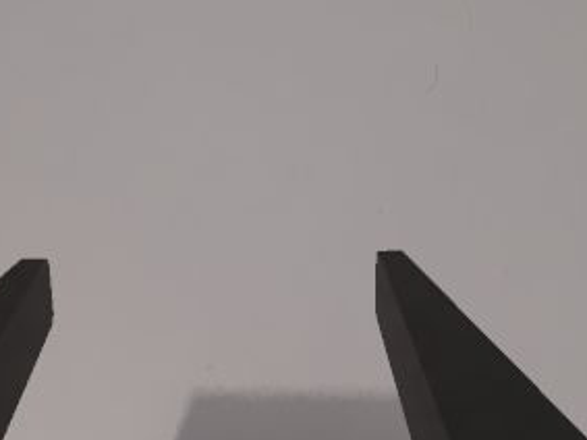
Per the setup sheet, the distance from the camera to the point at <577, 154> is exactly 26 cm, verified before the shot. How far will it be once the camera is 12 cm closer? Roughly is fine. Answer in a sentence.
It works out to 14 cm.

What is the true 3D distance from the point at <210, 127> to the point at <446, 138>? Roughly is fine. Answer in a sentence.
The segment joining the point at <210, 127> and the point at <446, 138> has a length of 7 cm.

